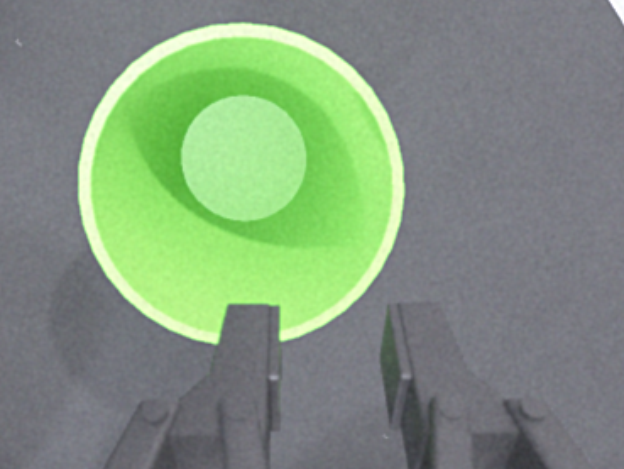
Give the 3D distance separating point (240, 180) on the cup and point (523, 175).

0.14 metres.

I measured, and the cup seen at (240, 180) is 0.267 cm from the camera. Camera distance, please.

0.267 cm can't be right. It looks like about 0.267 metres.

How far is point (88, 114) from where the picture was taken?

0.256 metres.

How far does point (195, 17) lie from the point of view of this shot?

0.253 metres.

